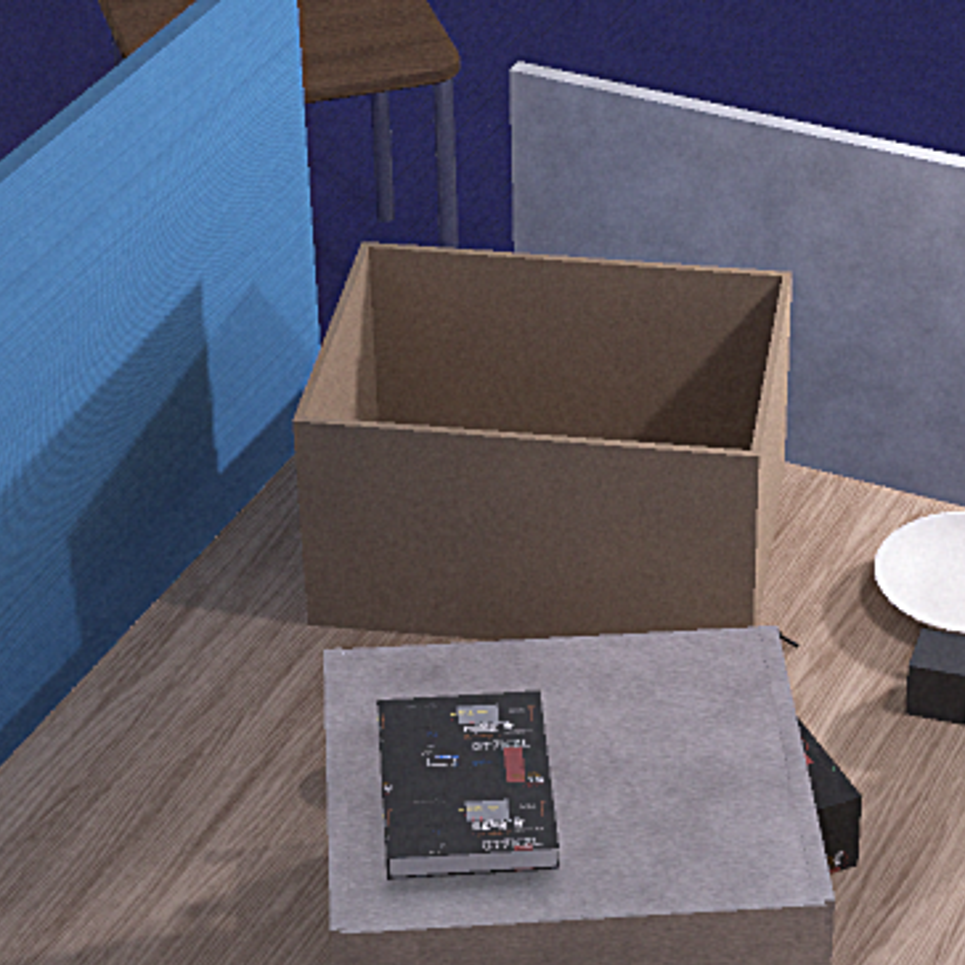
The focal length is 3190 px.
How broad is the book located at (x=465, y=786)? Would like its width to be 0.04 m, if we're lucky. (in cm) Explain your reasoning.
Distance from the camera ≈ 223.9 cm
Edge pixels: (384, 789), (550, 779)
Apparent span = sqrt((550 - 384)^2 + (789 - 779)^2) = 166 px
Physical span = distance from the camera * apparent span / focal length = 223.9 * 166 / 3190 = 11.7 cm
